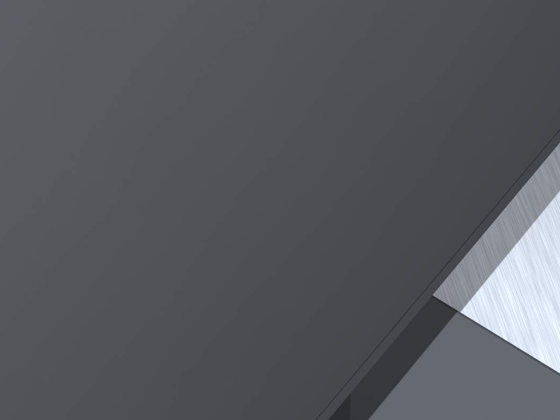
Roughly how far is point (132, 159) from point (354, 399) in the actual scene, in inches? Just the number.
12.7
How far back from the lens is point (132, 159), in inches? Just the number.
14.1
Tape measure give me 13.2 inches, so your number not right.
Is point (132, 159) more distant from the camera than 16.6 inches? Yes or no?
no
